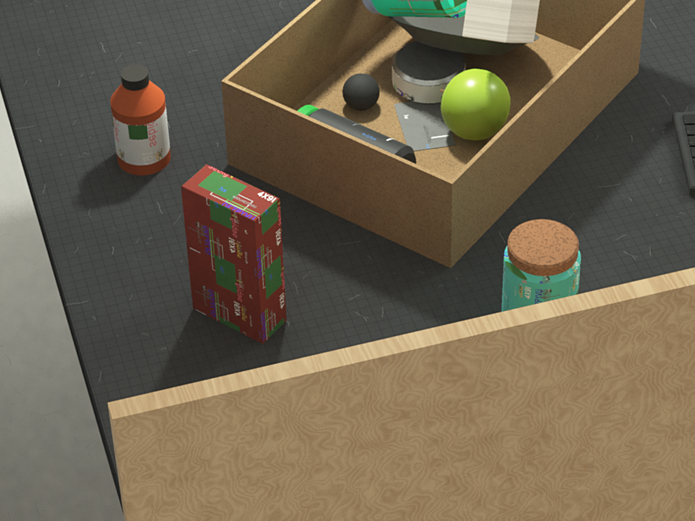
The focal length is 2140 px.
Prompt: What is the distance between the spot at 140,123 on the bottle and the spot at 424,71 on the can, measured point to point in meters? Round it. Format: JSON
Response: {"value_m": 0.3}

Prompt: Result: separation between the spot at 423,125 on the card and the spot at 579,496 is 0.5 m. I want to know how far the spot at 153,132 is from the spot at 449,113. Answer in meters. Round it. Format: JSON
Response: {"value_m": 0.3}

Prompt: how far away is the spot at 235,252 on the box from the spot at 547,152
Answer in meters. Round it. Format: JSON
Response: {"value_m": 0.4}

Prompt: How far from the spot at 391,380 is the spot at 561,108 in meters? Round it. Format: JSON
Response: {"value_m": 0.5}

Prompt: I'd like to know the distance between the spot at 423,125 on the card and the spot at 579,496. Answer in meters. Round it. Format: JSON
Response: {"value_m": 0.5}

